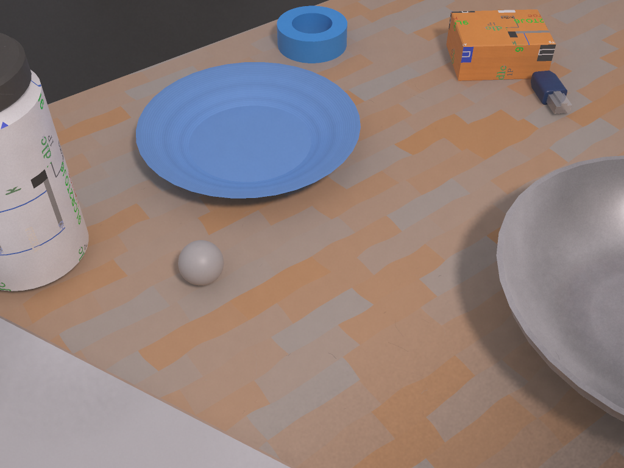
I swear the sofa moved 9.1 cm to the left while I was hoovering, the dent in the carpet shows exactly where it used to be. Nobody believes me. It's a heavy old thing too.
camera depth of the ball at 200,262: 39 cm
